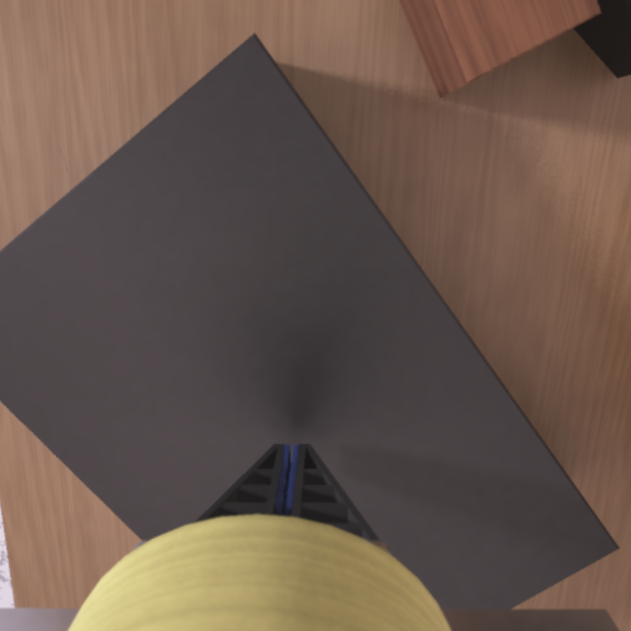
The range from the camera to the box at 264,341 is 5.8 inches.
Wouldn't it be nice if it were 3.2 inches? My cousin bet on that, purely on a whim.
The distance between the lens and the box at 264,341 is 5.8 inches.
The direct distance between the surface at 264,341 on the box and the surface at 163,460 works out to 1.9 inches.
